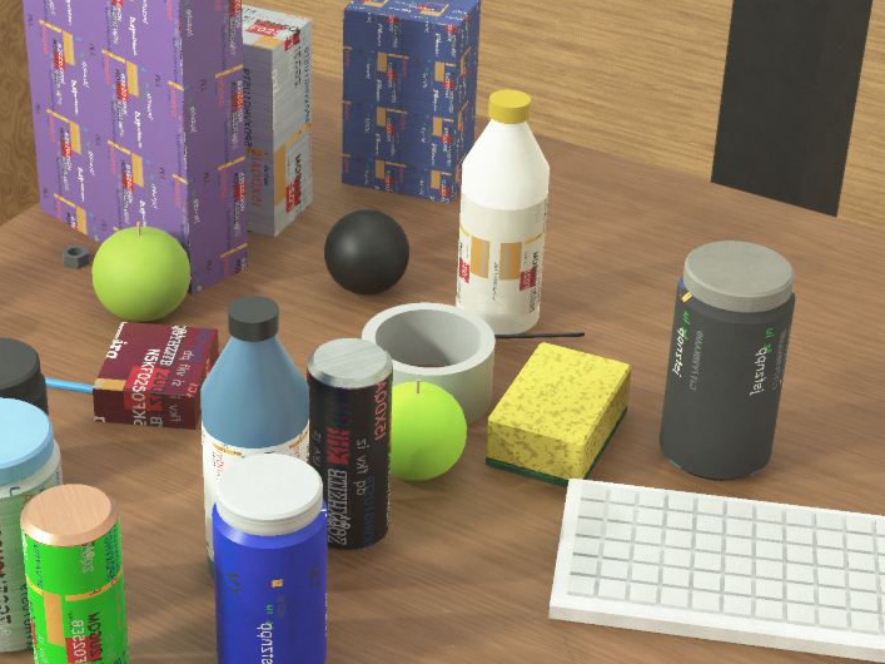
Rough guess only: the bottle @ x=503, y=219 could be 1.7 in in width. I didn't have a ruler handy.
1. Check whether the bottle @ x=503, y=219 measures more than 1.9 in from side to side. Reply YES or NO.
YES
